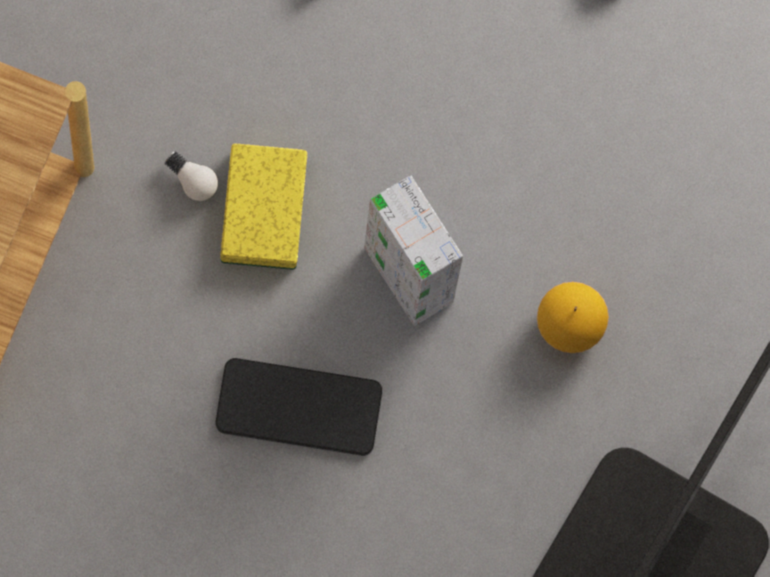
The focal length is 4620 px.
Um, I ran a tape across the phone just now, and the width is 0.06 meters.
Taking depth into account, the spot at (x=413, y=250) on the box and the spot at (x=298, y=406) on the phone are 0.19 meters apart.
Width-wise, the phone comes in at 0.06 meters.
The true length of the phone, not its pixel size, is 0.12 meters.
